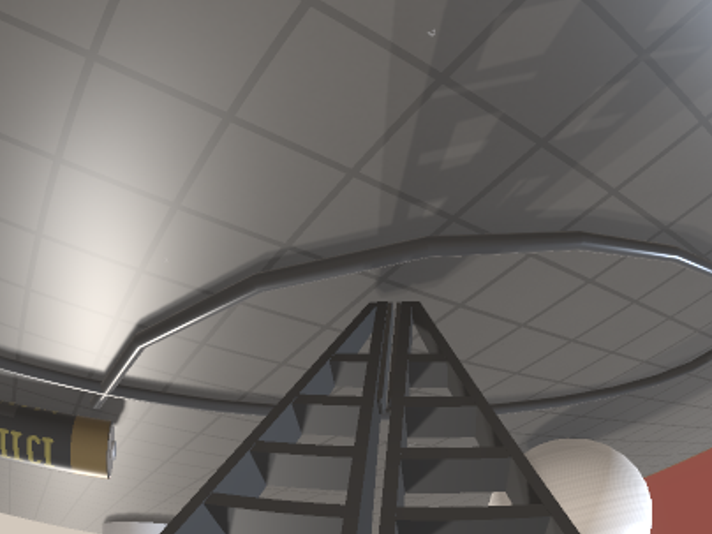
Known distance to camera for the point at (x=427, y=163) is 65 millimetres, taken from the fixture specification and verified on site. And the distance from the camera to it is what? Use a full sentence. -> Along the camera's viewing axis, the point at (x=427, y=163) is 65 millimetres out.
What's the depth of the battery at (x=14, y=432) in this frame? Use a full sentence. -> The depth of the battery at (x=14, y=432) is 114 millimetres.
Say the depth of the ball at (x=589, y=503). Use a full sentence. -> The range from the camera to the ball at (x=589, y=503) is 138 millimetres.
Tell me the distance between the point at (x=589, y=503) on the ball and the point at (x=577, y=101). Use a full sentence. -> The point at (x=589, y=503) on the ball and the point at (x=577, y=101) are 126 millimetres apart.
